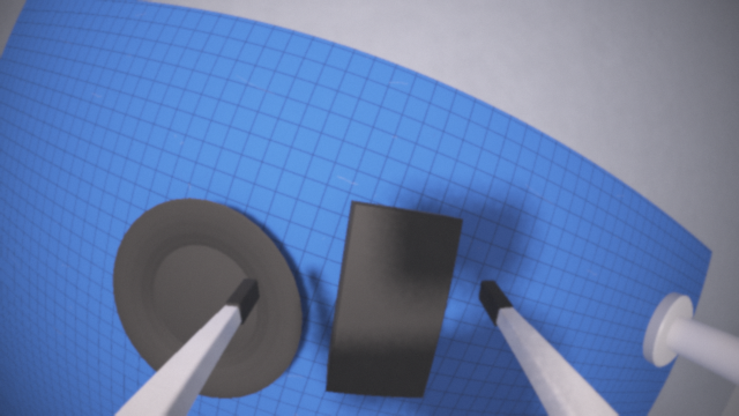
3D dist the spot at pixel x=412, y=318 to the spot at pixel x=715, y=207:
229.8 cm
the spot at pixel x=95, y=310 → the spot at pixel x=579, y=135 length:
136.1 cm
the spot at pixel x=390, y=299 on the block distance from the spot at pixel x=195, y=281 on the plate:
13.8 cm
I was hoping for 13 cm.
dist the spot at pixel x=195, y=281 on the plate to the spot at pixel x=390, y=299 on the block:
13.8 cm
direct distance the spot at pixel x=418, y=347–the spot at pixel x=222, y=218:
14.6 cm
